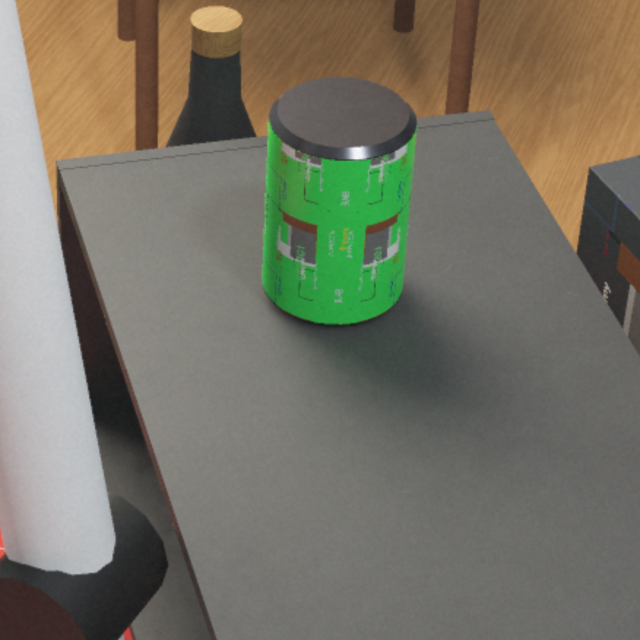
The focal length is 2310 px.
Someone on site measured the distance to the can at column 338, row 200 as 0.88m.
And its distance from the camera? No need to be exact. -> According to the information above, 0.88m.
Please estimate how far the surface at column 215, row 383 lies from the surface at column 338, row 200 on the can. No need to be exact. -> 0.08m
